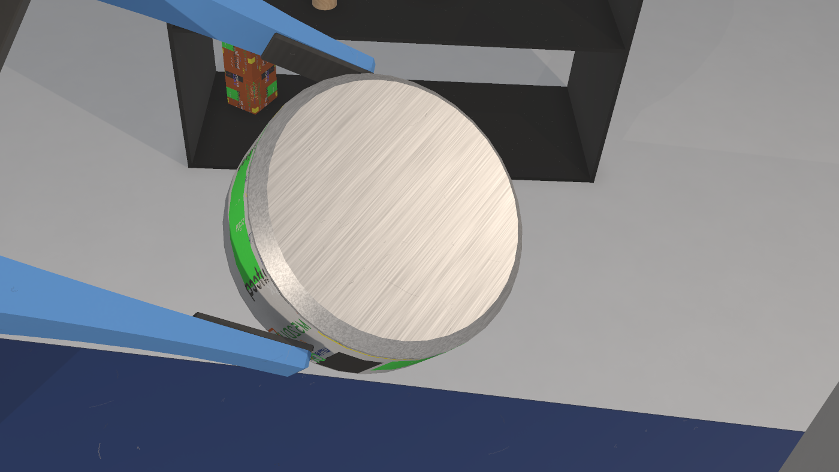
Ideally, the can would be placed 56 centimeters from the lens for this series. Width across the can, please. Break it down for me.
Distance ≈ 24.1 cm
Edge pixels: (253, 142), (497, 313)
Apparent size = √((497 − 253)² + (313 − 142)²) = 298 px
Focal length ≈ 870 px
True size = distance × apparent size ÷ focal length = 24.1 × 298 ÷ 870 = 8.3 cm
